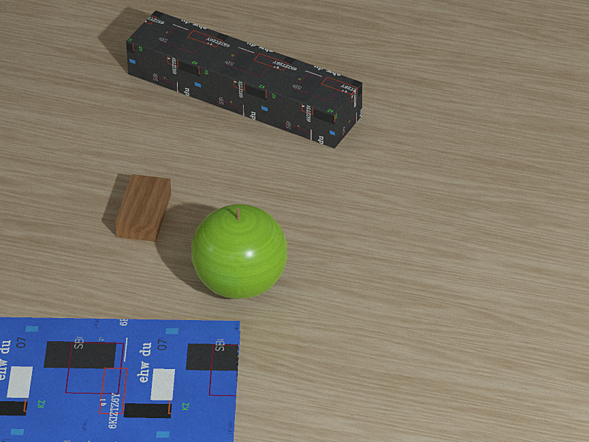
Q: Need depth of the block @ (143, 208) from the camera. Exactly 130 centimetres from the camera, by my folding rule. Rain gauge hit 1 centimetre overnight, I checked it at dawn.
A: 130 centimetres.
